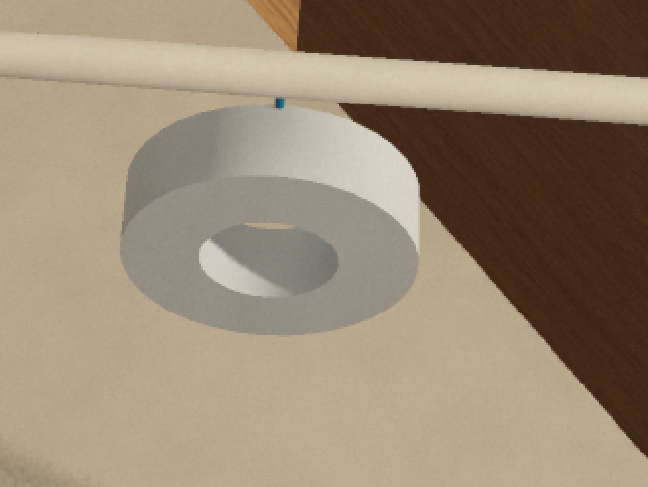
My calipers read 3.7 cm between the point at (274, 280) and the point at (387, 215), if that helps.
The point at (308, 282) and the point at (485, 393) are 35.3 cm apart.
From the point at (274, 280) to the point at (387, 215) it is 3.7 cm.
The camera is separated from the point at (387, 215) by 39 cm.
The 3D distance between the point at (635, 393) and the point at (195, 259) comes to 72.6 cm.
